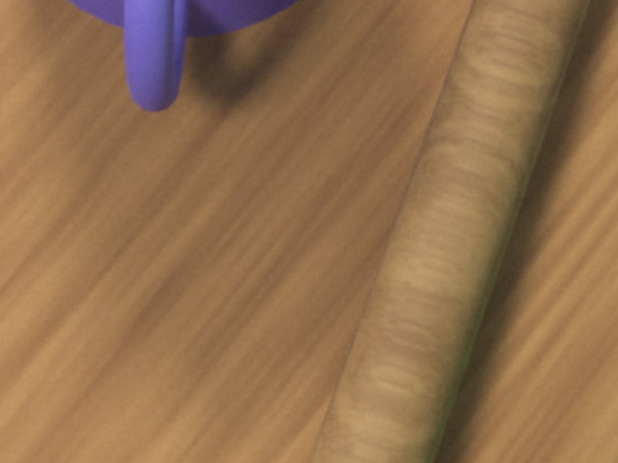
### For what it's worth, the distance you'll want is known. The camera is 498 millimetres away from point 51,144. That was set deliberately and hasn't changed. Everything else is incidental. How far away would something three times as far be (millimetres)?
That comes to 1494 millimetres.

